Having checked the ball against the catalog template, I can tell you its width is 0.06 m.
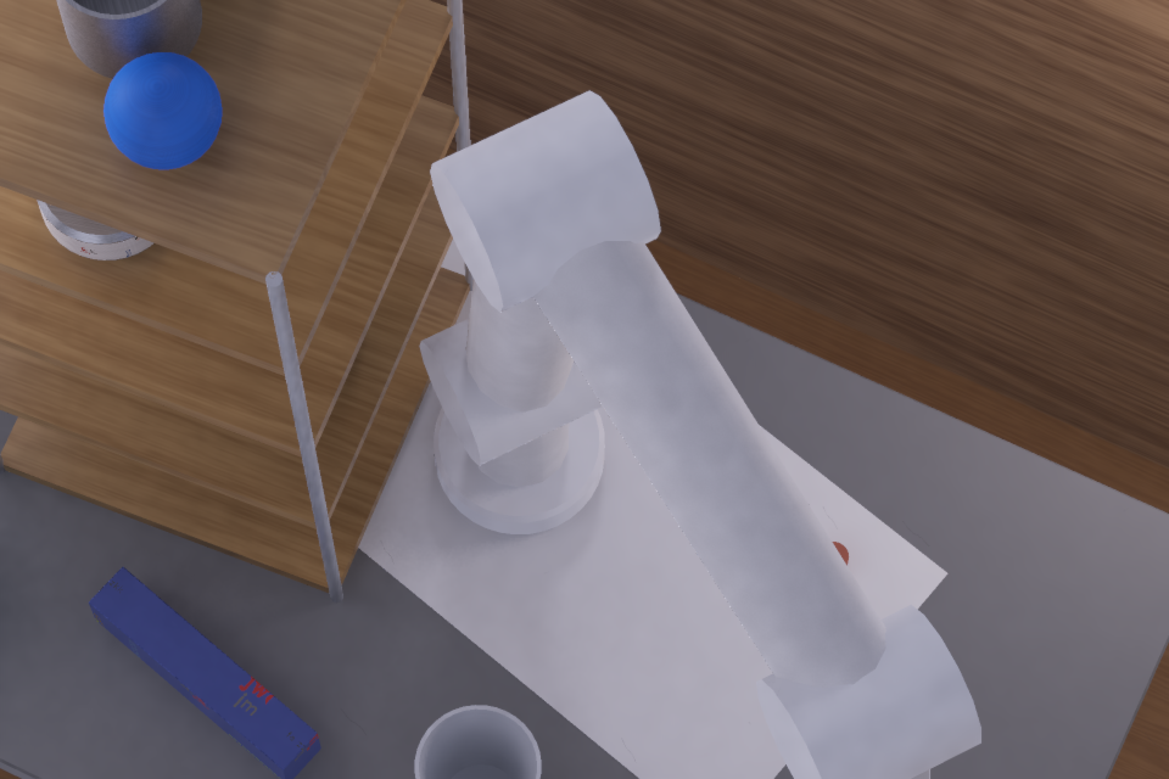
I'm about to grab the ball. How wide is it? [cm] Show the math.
Physical size = 6.0 cm (given)
There's nothing to calculate: the width is 6.0 cm.
